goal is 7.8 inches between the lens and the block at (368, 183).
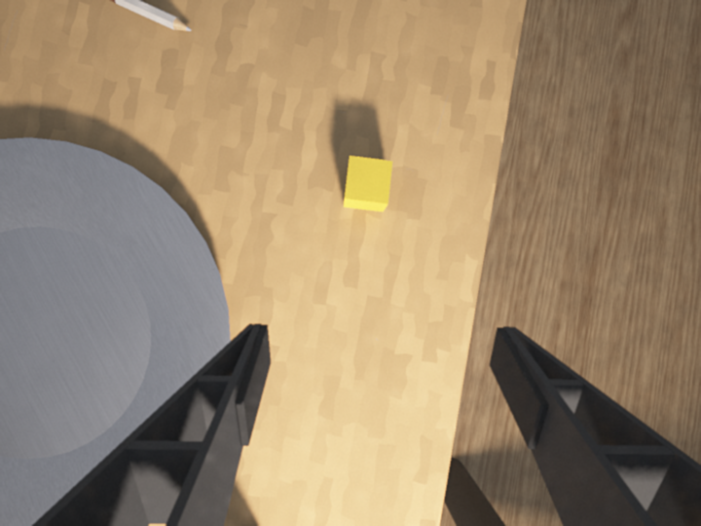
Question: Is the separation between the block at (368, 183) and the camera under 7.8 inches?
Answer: no

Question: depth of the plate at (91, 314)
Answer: 10.4 inches

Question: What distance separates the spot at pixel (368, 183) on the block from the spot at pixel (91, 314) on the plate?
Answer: 7.8 inches

